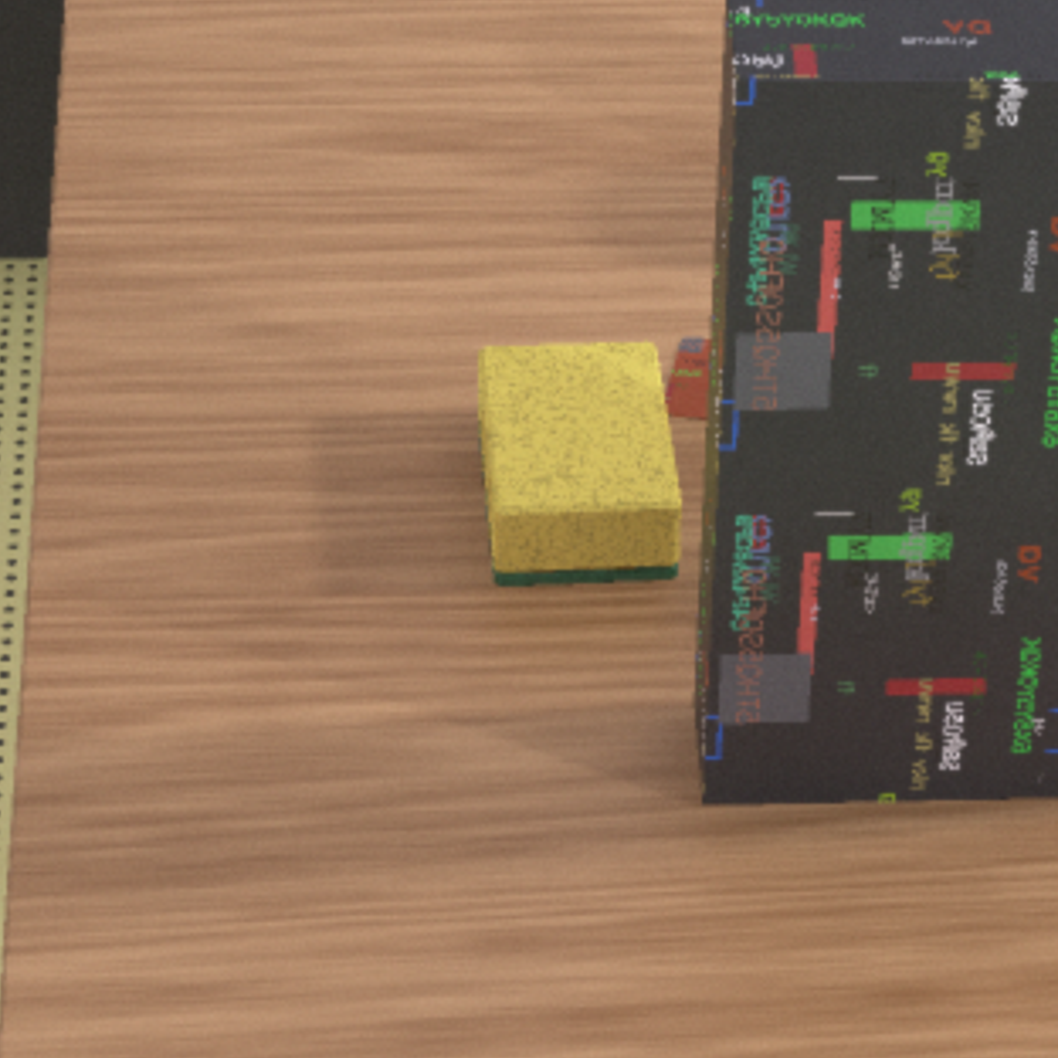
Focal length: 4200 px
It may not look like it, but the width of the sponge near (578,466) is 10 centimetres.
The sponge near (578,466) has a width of 10 centimetres.
